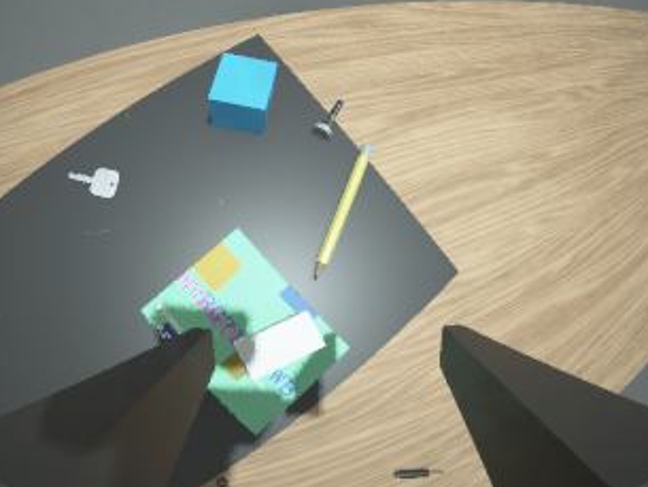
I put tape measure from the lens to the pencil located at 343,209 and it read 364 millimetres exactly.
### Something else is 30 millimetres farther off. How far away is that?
Going by the figure you gave, it's 394 millimetres.

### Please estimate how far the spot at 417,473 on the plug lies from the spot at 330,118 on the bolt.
Straight line: 366 millimetres.

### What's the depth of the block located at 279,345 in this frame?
That's 251 millimetres.

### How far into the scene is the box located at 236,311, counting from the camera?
284 millimetres from the camera.

